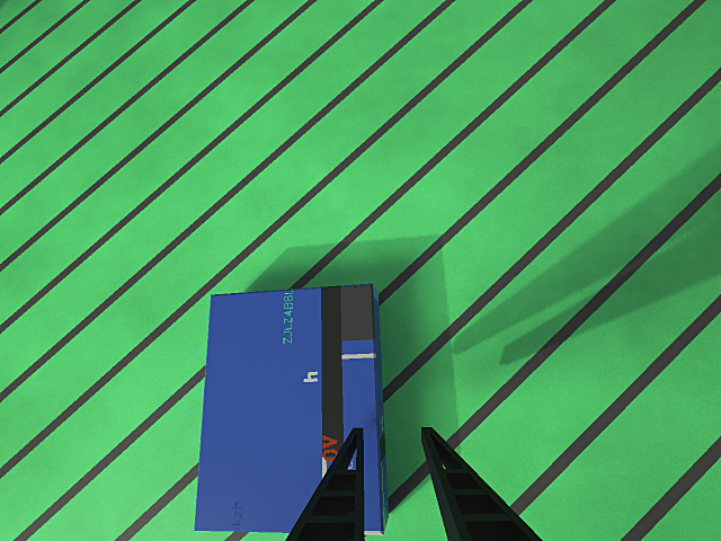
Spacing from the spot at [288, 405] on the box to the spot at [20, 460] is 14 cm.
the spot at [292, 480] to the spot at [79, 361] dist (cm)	13
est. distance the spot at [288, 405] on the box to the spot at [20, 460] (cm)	14
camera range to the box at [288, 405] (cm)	15
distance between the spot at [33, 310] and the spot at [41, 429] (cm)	6
